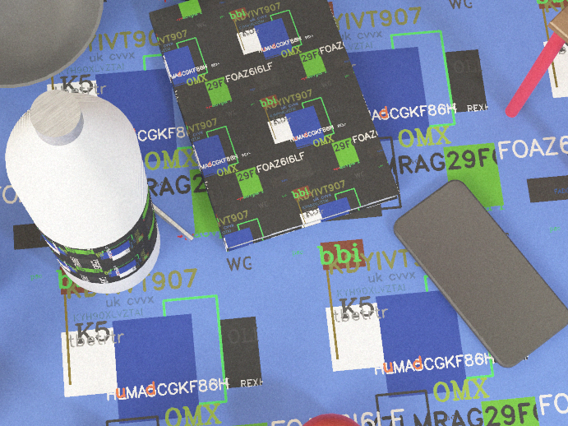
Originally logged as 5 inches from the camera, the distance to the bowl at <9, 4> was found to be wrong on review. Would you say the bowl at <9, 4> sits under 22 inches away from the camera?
No
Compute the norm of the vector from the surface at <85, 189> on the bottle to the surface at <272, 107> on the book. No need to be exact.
~12 inches
